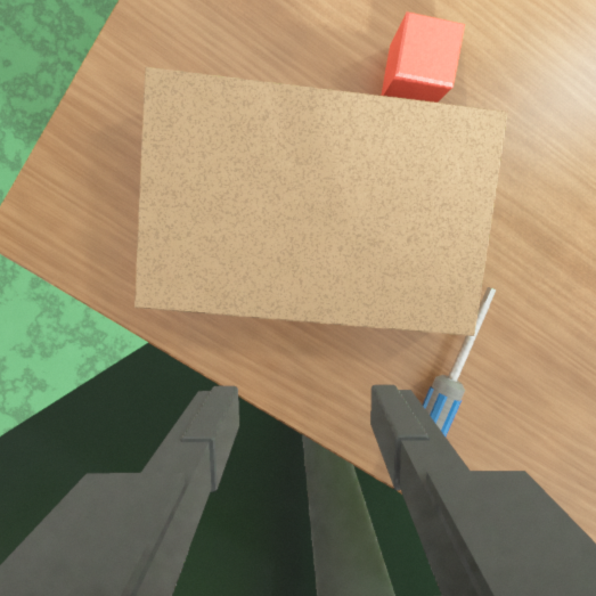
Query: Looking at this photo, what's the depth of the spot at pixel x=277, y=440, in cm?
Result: Approximately 82.5 cm.
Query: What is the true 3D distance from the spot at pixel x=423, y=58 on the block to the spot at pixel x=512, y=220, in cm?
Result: Approximately 11.5 cm.
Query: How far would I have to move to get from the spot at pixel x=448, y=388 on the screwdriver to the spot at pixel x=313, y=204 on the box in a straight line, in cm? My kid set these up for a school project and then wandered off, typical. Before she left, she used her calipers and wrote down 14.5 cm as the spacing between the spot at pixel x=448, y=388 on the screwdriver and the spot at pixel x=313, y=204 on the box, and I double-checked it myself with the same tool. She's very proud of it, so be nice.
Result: 14.5 cm.
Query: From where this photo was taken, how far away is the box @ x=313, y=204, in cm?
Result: Approximately 18.6 cm.
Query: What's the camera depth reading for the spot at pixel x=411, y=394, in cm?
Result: Approximately 13.6 cm.
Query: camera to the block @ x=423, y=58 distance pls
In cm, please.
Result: Approximately 18.4 cm.
